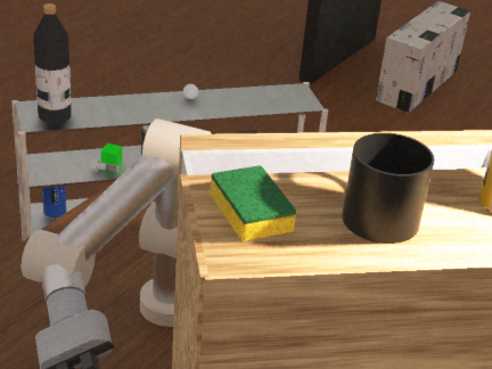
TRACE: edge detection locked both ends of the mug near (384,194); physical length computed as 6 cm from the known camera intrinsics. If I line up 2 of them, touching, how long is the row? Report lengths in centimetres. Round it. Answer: 12 cm
